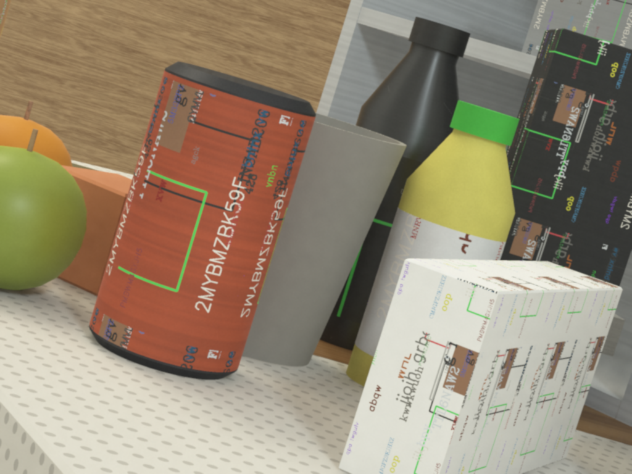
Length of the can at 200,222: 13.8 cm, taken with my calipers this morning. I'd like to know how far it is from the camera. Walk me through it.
Physical size ≈ 13.8 cm (given)
Edge pixels: (157, 370), (244, 79)
Size in the image = √((244 - 157)² + (370 - 79)²) = 304 px
Focal length ≈ 1620 px
Depth = focal length · physical size / size in the image = 1620 · 13.8 / 304 = 73.5 cm
